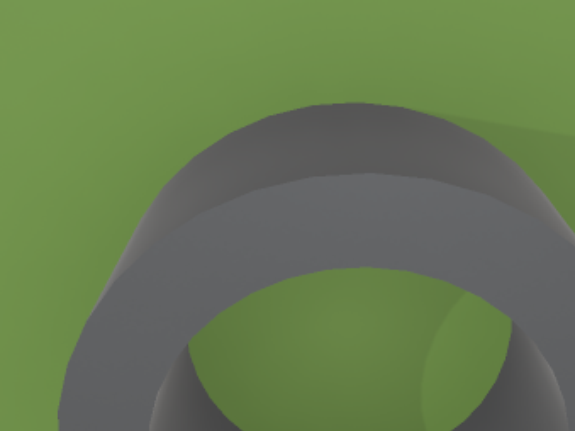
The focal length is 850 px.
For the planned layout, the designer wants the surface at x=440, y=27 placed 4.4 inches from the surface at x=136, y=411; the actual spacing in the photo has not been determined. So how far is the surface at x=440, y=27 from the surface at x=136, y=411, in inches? I get 3.7 inches.
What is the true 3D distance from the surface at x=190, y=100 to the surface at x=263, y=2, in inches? Around 1 inch.
